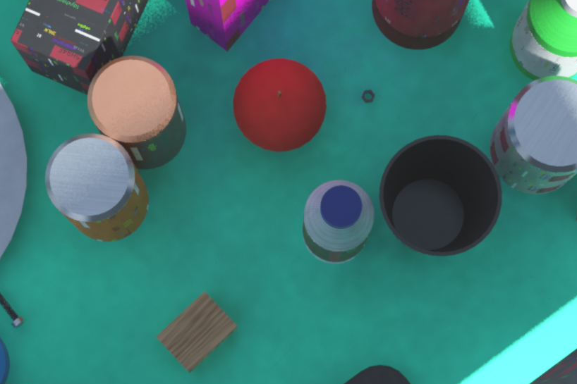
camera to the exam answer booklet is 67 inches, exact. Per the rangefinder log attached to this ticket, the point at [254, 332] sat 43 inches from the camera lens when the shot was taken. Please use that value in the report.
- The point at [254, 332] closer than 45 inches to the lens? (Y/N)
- Y
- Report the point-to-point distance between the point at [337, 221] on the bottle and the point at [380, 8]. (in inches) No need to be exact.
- about 8 inches
